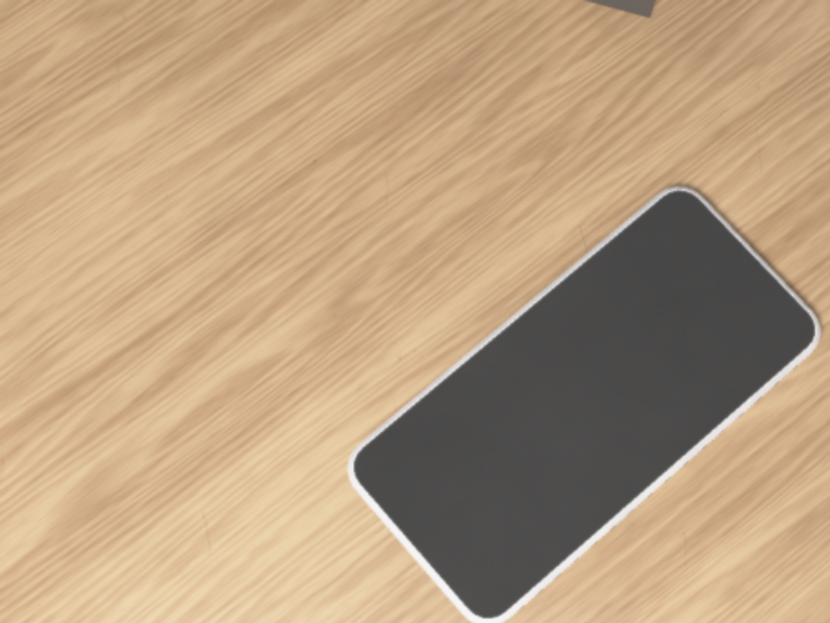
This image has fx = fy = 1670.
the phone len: 158 millimeters
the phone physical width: 76 millimeters
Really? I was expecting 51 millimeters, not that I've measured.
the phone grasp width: 76 millimeters
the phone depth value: 565 millimeters
